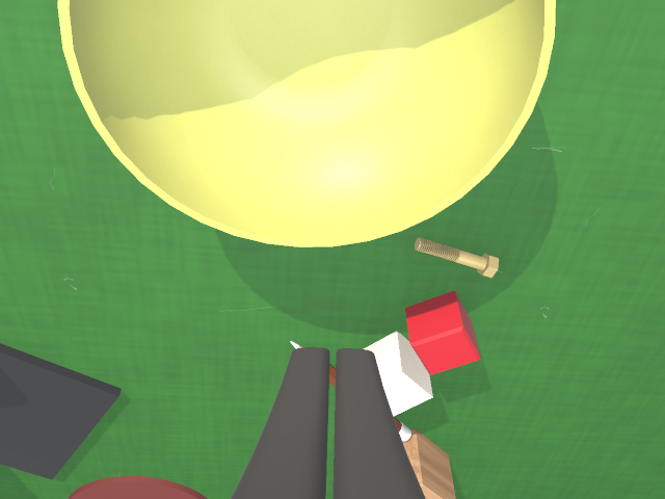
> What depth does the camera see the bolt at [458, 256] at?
~28.3 cm.
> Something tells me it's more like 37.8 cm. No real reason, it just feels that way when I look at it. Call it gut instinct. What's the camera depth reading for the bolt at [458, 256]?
~28.3 cm.
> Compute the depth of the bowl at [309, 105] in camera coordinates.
~23.7 cm.
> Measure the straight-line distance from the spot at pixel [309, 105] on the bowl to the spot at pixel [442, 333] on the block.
~12 cm.
